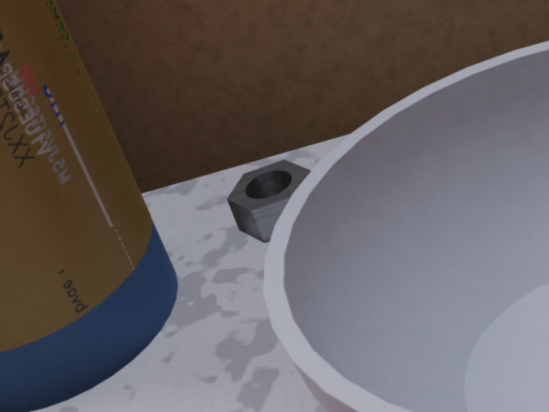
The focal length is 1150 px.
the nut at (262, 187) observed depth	245 millimetres.
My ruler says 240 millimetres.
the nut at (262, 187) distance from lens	240 millimetres.
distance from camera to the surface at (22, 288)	196 millimetres.
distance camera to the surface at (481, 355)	180 millimetres.
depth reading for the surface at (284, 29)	245 millimetres.
